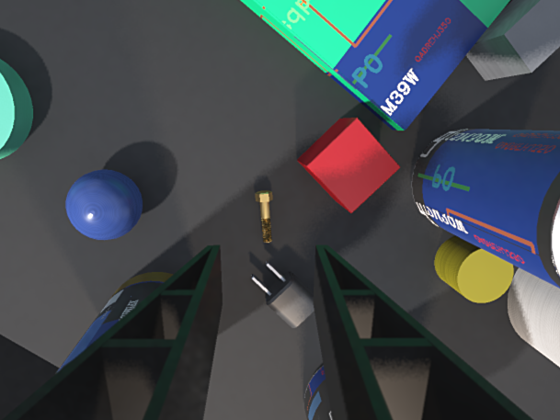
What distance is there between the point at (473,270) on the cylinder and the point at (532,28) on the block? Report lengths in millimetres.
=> Approx. 139 millimeters
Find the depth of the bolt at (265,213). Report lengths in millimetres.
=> Approx. 240 millimeters
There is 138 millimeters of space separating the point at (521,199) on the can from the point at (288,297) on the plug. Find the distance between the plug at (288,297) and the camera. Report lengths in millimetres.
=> Approx. 240 millimeters
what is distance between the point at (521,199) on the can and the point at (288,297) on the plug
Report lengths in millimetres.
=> 138 millimeters
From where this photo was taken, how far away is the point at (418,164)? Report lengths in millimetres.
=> Approx. 243 millimeters
